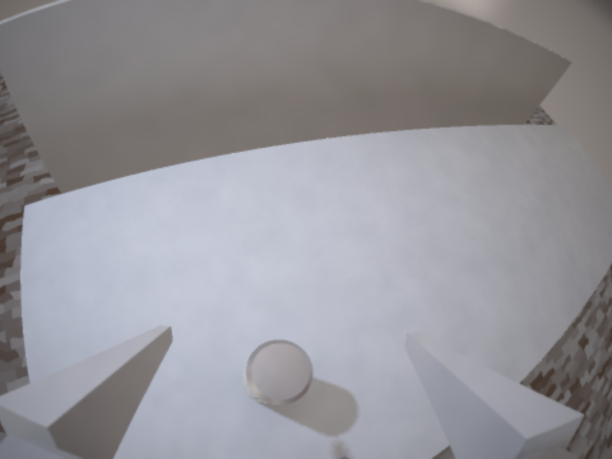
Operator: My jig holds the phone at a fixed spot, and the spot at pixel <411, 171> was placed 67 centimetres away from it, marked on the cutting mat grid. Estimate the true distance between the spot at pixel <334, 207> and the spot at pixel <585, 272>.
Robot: 79 centimetres.
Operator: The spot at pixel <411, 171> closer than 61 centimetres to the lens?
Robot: No.
